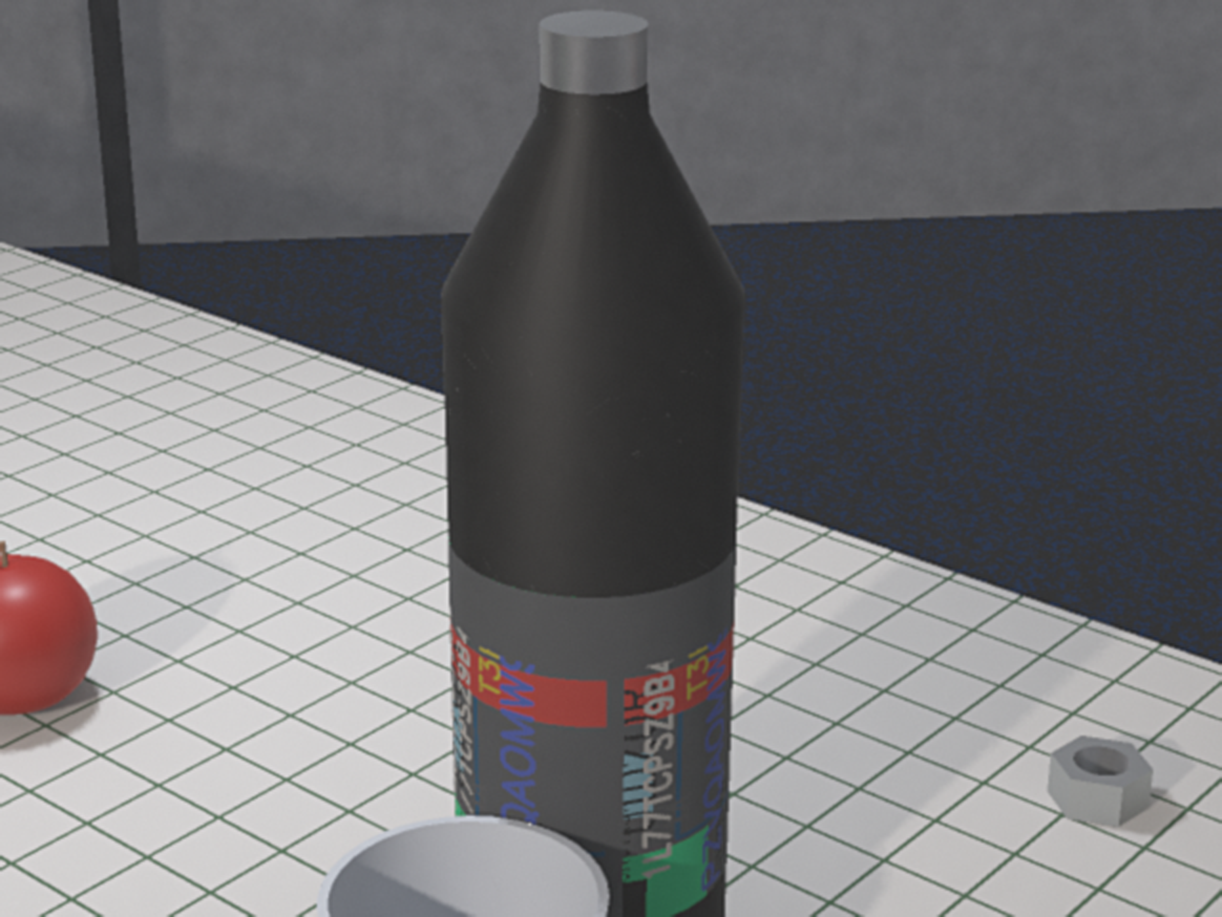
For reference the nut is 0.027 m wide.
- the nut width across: 0.027 m
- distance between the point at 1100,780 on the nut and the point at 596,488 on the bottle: 0.21 m
